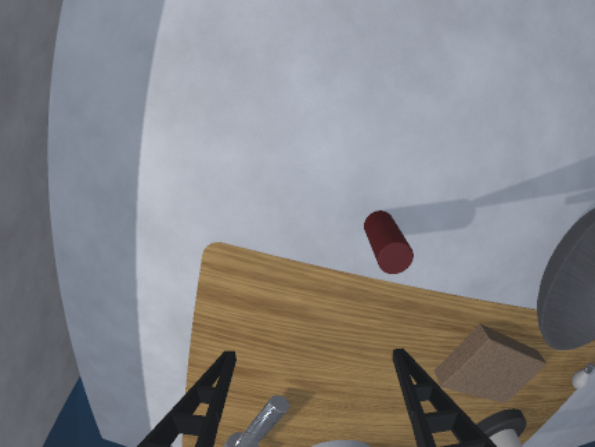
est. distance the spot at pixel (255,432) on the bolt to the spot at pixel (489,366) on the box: 235 mm
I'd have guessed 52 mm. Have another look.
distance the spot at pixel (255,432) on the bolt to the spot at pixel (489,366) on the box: 235 mm
